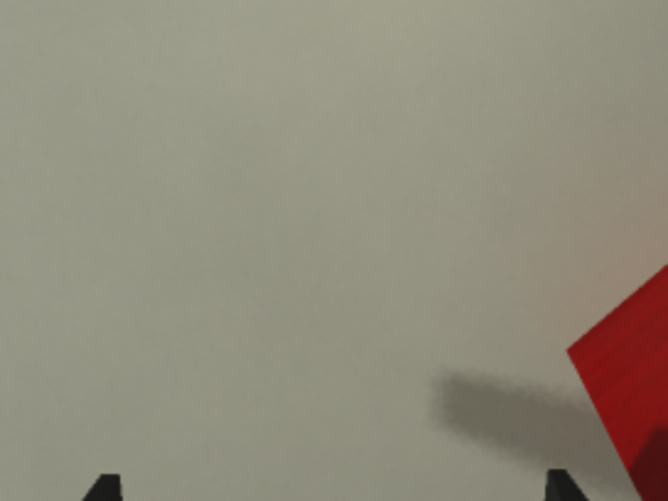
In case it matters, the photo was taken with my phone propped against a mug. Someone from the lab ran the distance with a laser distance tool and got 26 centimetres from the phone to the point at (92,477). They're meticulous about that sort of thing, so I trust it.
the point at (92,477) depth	26 centimetres.
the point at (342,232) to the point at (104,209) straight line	6 centimetres.
